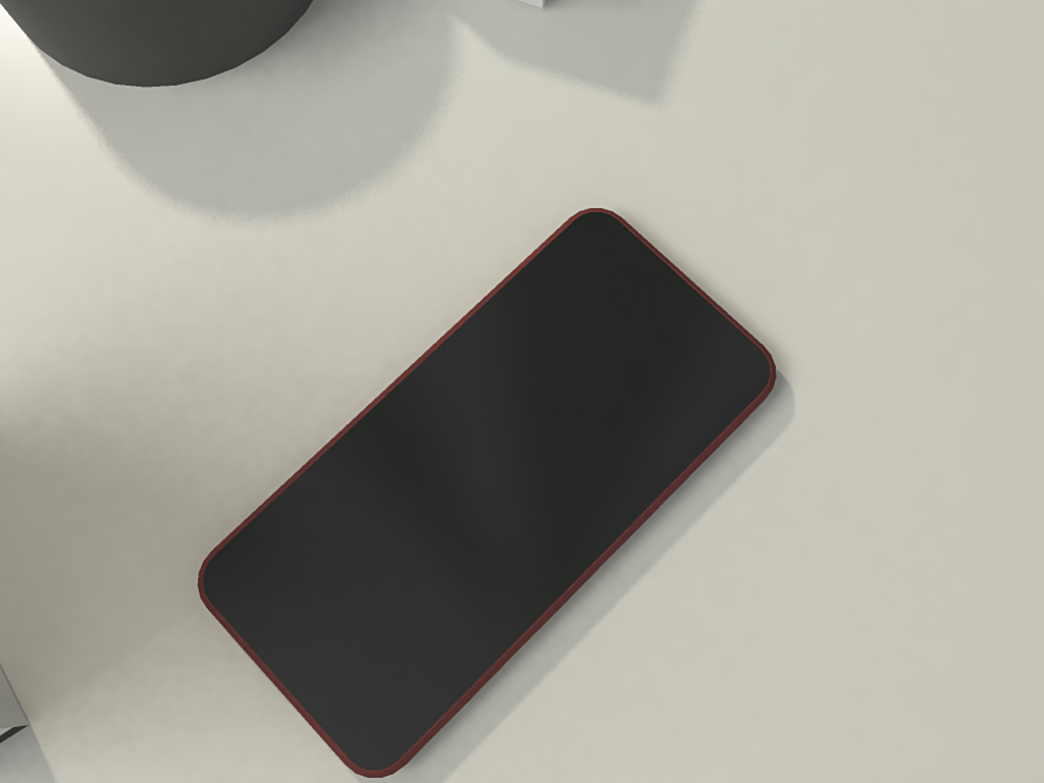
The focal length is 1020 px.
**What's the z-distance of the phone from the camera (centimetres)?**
It's roughly 27 centimetres from the lens.

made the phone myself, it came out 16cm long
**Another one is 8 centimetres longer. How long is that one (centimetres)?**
That would be 24 centimetres.

